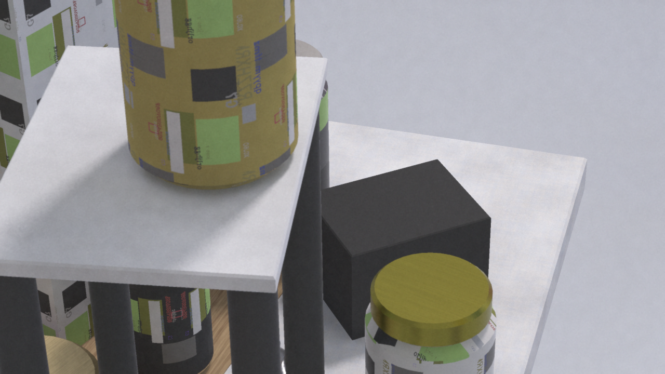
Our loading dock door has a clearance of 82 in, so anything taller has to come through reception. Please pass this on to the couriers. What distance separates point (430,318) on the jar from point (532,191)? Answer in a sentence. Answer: Going straight from point (430,318) on the jar to point (532,191) covers 13.6 in.
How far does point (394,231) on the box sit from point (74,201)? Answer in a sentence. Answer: The Euclidean distance from point (394,231) on the box to point (74,201) measures 13.8 in.
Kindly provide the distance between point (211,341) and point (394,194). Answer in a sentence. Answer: Measured in 3D, the distance from point (211,341) to point (394,194) is 5.7 in.
